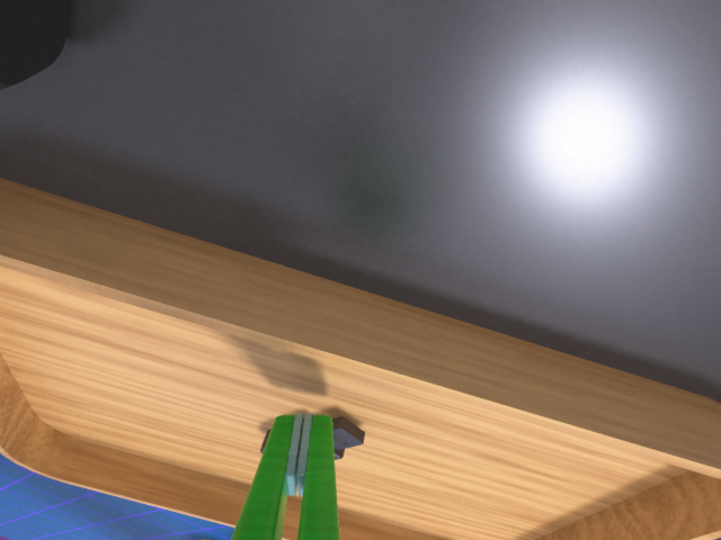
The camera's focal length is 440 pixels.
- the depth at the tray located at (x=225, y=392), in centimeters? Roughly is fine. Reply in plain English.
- It's about 15 centimetres away.
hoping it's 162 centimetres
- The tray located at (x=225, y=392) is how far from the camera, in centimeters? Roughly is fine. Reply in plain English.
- 15 centimetres from the camera.
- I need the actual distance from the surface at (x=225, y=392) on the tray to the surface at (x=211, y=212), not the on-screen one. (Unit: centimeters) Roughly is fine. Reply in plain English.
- Estimated: 8 centimetres.
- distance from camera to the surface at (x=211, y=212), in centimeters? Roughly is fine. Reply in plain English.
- 10 centimetres, roughly.
